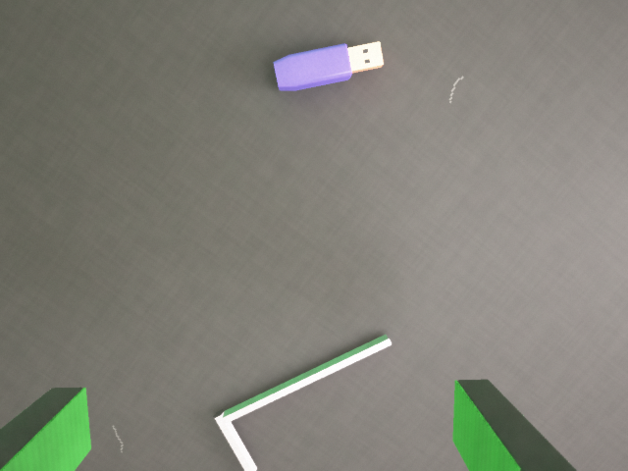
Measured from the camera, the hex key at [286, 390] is 7 inches away.
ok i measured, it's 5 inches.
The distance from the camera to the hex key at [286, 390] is 5 inches.
